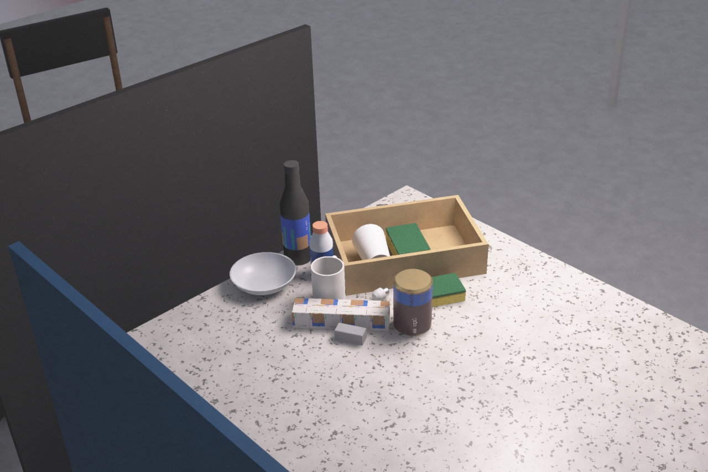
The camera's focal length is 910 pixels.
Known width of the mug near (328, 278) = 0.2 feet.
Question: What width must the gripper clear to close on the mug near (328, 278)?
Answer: 0.2 feet

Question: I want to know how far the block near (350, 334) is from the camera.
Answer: 5.4 feet

